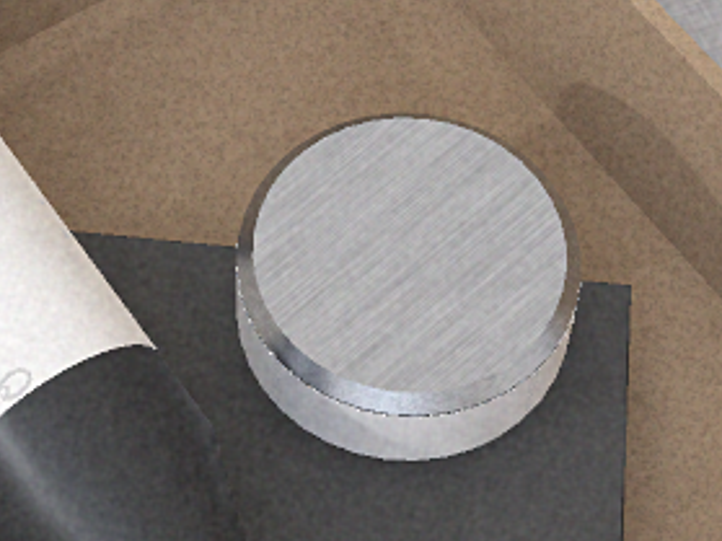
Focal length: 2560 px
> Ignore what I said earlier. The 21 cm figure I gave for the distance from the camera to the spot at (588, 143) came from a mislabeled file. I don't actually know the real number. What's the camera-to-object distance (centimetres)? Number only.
72.1
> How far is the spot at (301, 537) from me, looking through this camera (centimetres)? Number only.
62.8
